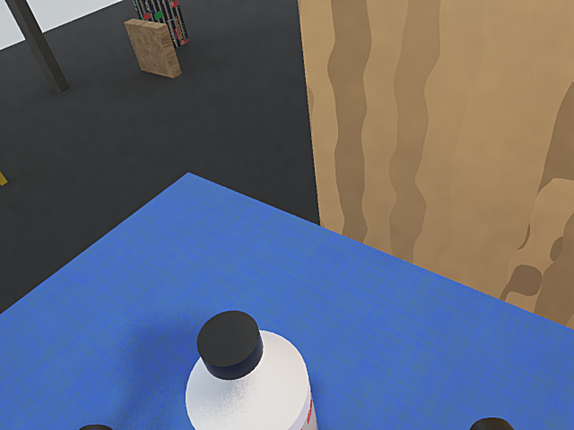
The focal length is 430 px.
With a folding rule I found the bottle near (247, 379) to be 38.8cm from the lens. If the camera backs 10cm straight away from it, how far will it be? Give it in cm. 48.8cm
